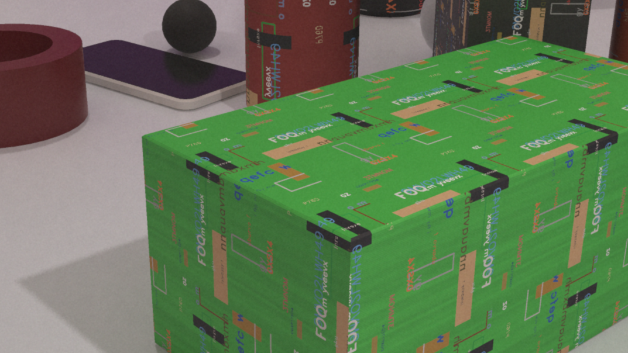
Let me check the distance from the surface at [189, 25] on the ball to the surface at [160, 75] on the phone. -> 0.071 meters
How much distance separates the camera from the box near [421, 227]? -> 0.308 meters
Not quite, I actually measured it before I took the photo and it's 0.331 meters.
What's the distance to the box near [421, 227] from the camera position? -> 0.331 meters
